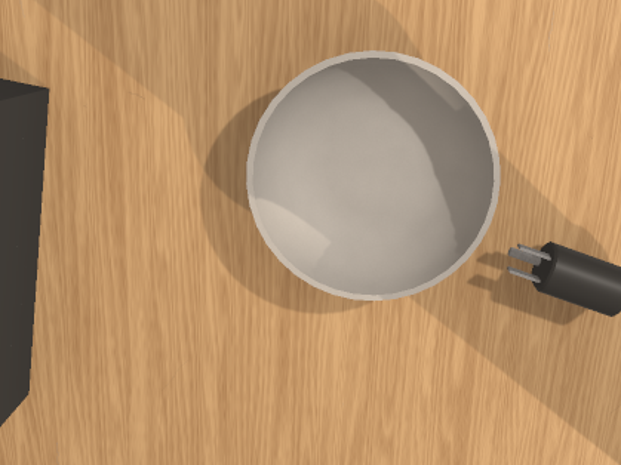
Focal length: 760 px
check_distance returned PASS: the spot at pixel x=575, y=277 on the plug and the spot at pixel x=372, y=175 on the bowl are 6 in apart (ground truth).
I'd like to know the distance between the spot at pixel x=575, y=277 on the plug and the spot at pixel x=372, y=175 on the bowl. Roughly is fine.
6 in

